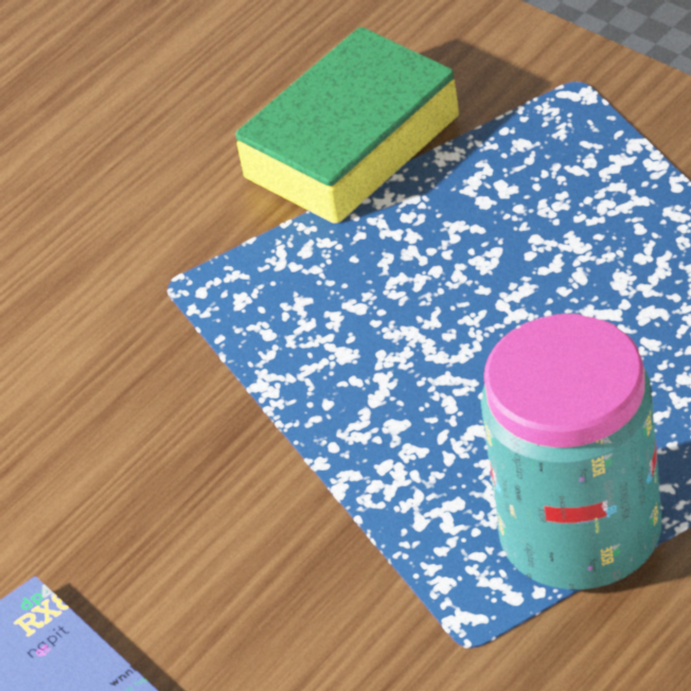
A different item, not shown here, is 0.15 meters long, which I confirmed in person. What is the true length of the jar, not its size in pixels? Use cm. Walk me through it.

Distance from the camera ≈ 141.2 cm
Opposite edges: (556, 315), (590, 587)
Apparent span = √((590 - 556)² + (587 - 315)²) = 274 px
Focal length ≈ 2900 px
True span = distance from the camera × apparent span / focal length = 141.2 × 274 / 2900 = 13.3 cm
